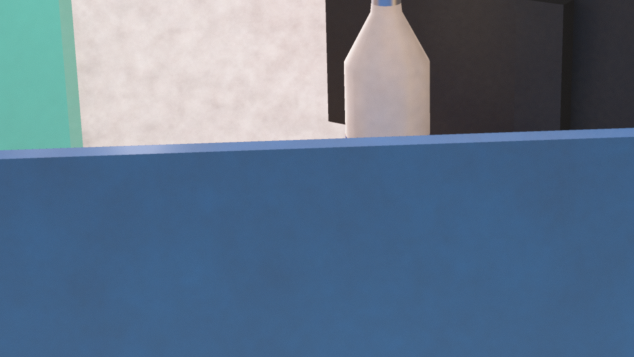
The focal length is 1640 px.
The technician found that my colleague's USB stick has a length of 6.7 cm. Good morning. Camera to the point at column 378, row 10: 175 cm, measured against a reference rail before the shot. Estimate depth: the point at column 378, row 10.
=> 175 cm
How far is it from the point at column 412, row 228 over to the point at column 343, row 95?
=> About 74 cm
